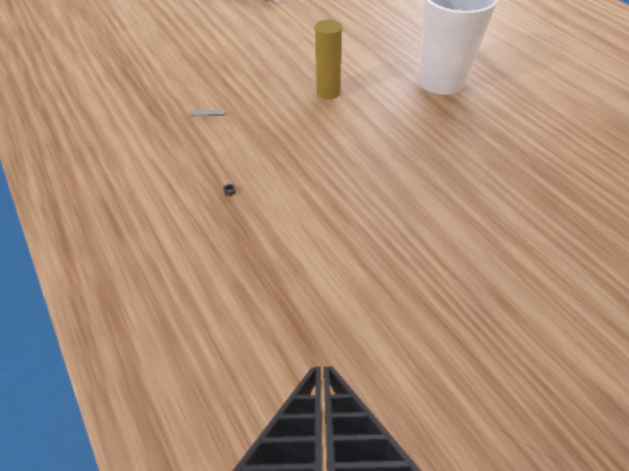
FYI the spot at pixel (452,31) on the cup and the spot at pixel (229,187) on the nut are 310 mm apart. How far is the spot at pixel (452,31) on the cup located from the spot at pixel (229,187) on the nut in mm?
310 mm
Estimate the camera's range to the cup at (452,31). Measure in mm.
546 mm
